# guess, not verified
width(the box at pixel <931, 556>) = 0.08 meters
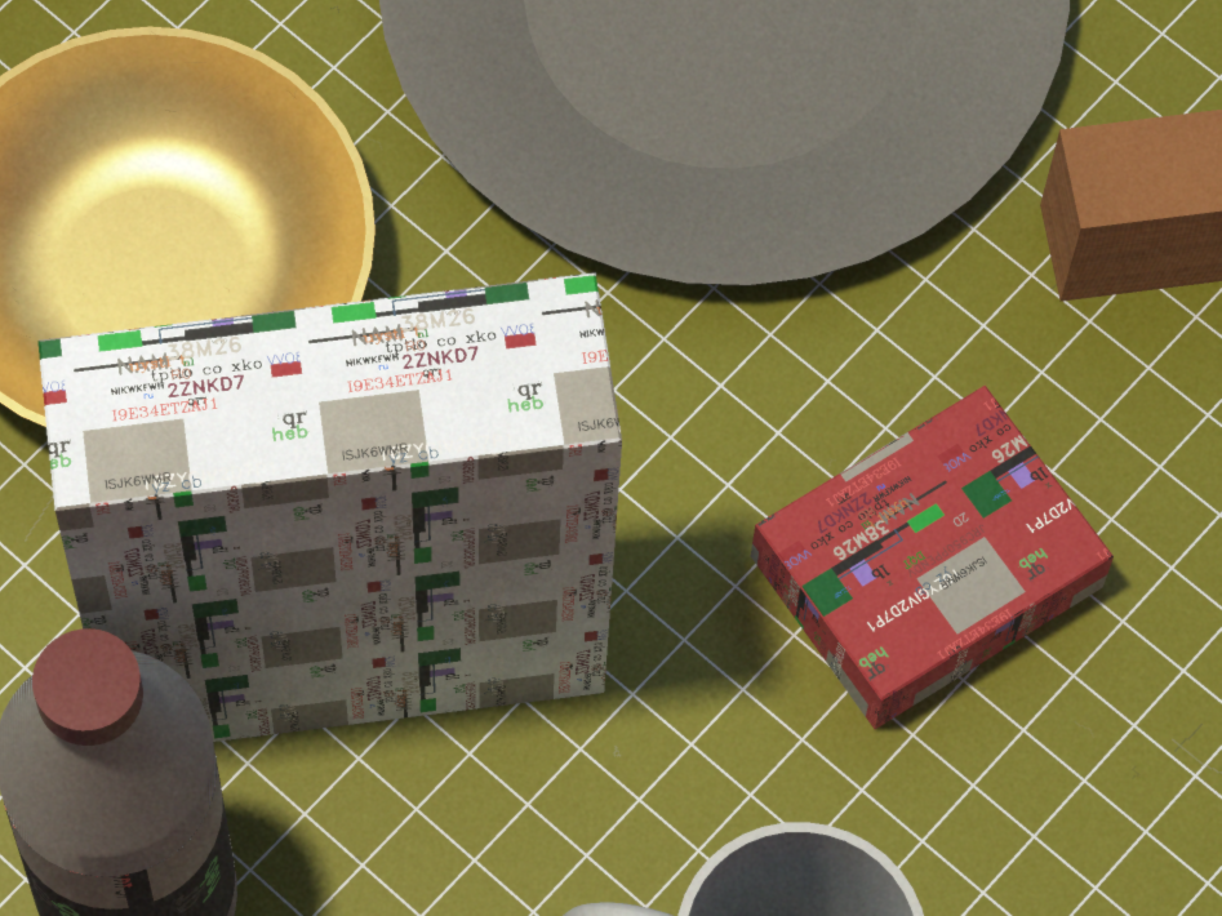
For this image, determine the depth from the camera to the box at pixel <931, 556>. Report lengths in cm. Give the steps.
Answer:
True size ~ 9.5 cm
Edges: (805, 633), (1054, 477)
Size in pixels = sqrt((1054 - 805)**2 + (633 - 477)**2) = 294 px
Focal length ~ 4510 px
Depth = focal length * true size / size in pixels = 4510 * 9.5 / 294 = 145.7 cm
